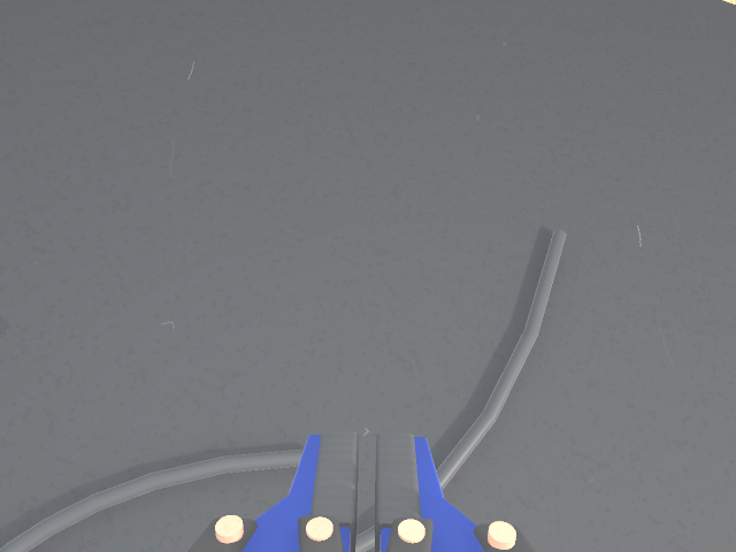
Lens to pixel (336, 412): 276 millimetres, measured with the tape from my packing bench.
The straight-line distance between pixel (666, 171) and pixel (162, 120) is 314 millimetres.
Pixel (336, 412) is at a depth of 276 millimetres.
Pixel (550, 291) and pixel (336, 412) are 136 millimetres apart.
